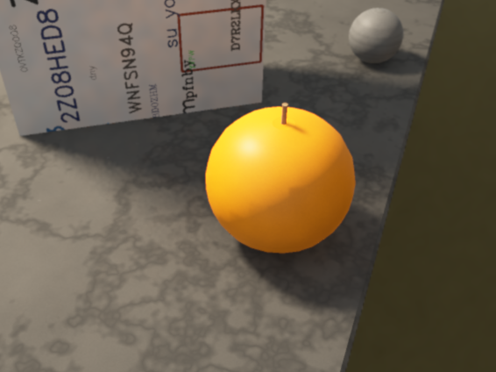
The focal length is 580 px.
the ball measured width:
38 mm
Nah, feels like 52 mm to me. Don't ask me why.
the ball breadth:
38 mm
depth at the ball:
419 mm
